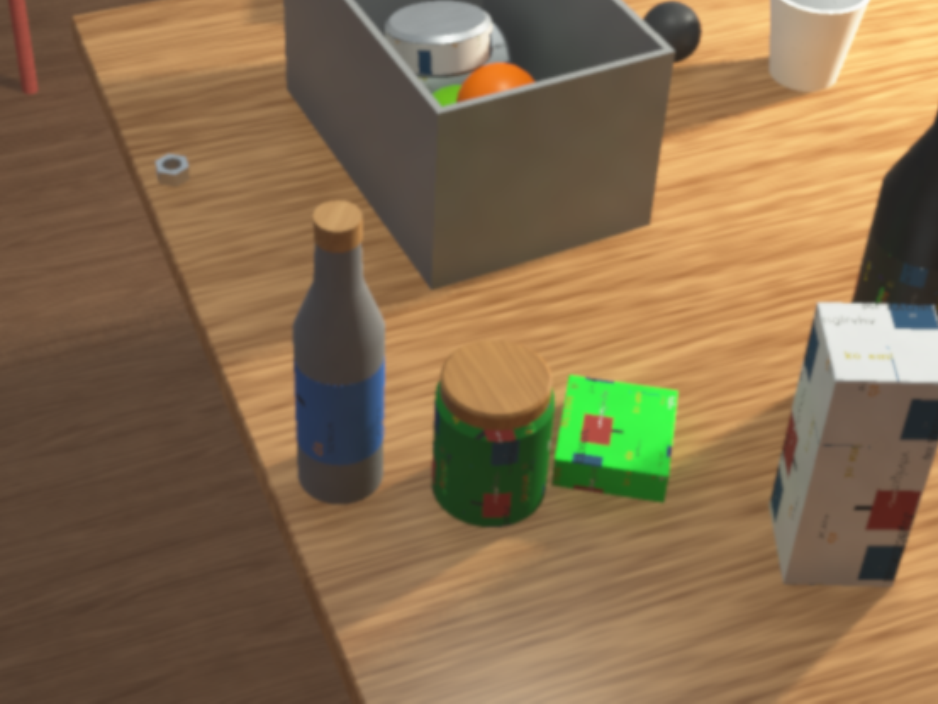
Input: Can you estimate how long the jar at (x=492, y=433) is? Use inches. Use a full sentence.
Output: The overall length of the jar at (x=492, y=433) works out to 5 in.
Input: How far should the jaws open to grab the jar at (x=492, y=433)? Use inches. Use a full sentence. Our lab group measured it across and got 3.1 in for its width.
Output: The jar at (x=492, y=433) has a width of 3.1 in.
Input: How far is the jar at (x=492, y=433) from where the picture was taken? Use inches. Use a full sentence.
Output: The z-distance from the camera to the jar at (x=492, y=433) is 44.7 in.
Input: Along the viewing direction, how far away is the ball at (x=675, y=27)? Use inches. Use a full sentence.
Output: The ball at (x=675, y=27) is at a depth of 62.7 in.
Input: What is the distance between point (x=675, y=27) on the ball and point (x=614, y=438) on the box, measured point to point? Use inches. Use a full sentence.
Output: Taking depth into account, point (x=675, y=27) on the ball and point (x=614, y=438) on the box are 20.3 in apart.
